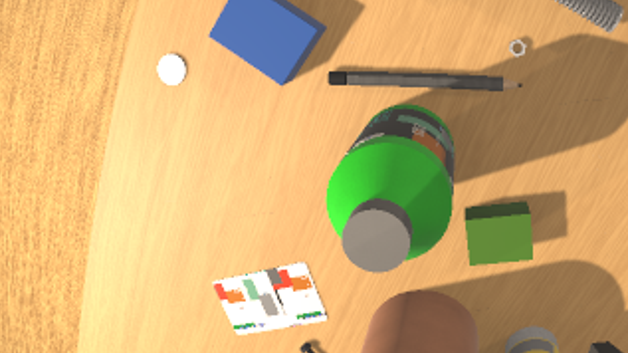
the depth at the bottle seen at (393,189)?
~24.4 cm

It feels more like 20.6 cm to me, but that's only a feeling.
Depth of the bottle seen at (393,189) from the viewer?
~24.4 cm

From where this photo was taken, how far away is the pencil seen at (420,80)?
~33.5 cm

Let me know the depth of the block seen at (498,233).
~33.8 cm

